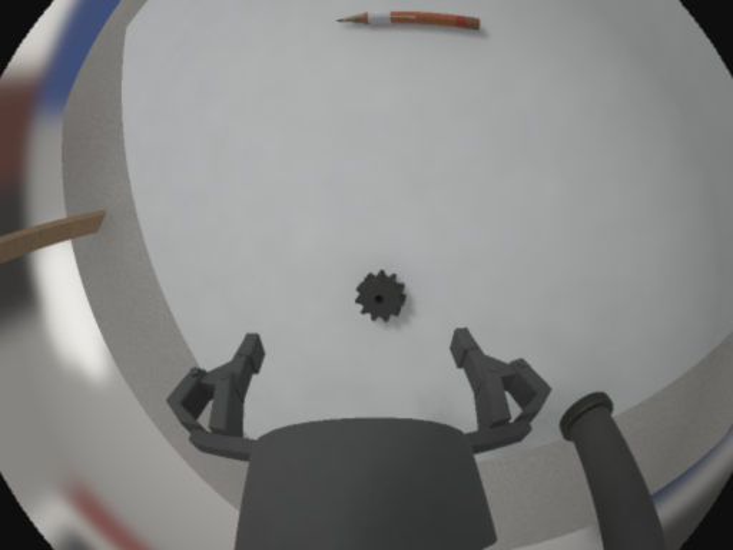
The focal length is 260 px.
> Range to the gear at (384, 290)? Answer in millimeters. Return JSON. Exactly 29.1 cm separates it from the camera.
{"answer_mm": 291}
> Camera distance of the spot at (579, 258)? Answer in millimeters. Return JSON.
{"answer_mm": 242}
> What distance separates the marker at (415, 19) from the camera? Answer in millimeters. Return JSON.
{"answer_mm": 193}
